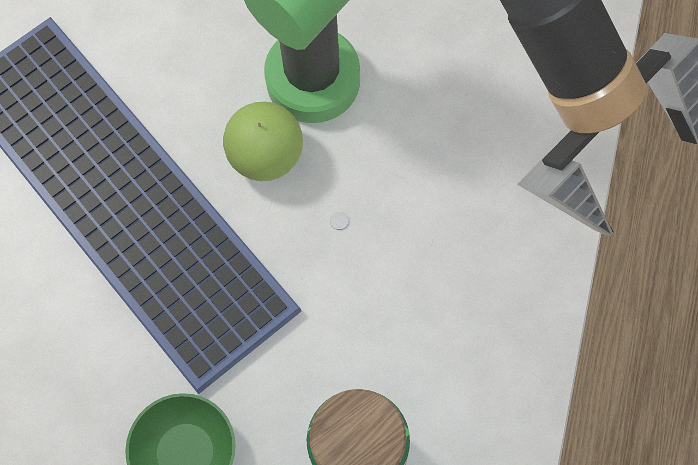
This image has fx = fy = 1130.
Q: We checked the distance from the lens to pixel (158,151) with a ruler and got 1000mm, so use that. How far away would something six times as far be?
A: 6000mm
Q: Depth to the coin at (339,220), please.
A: 986mm
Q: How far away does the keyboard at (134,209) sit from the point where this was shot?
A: 982mm
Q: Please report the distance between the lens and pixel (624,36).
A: 1043mm
